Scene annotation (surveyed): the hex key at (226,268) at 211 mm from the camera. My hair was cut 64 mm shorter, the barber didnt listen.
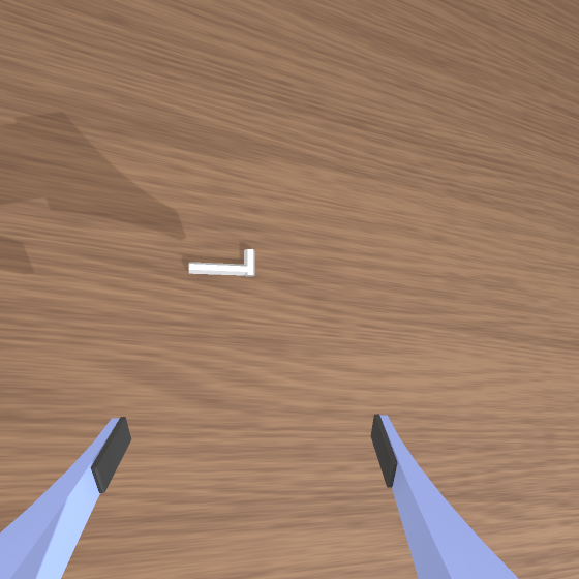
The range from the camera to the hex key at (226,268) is 211 mm.
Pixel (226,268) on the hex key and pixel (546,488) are 326 mm apart.
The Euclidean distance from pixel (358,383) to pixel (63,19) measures 317 mm.
